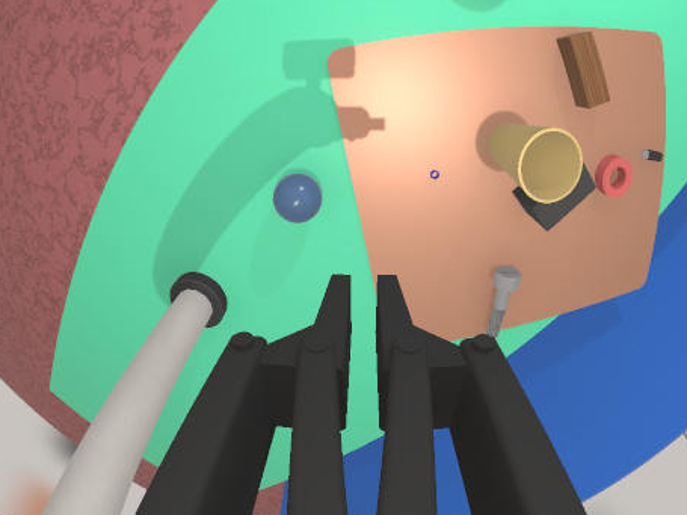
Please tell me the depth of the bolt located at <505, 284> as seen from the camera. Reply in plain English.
Its depth is about 41.8cm.
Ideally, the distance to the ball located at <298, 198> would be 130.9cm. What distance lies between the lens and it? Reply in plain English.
About 35.9cm from the camera.
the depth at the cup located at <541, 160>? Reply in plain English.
It's about 32.7cm away.
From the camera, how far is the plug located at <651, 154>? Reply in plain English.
Maybe 33.9cm.
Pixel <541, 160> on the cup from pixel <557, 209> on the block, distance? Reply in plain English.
About 6cm apart.
